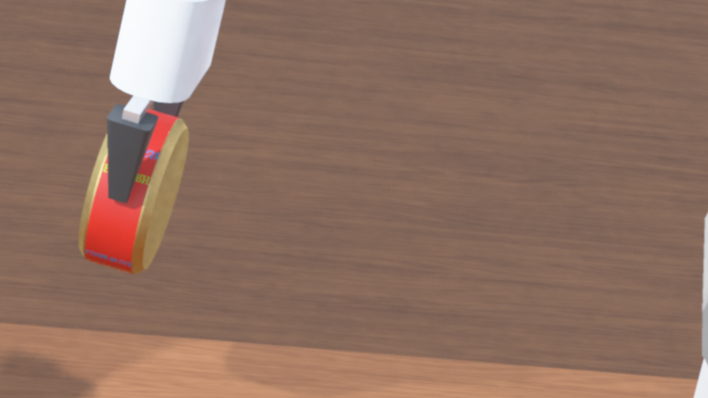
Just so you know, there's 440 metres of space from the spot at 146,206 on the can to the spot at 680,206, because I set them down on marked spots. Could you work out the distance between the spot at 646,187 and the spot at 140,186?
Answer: approx. 2.77 metres
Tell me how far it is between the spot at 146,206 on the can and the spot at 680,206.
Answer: It looks closer to 2.73 metres, so I'd double-check that 440 metres.
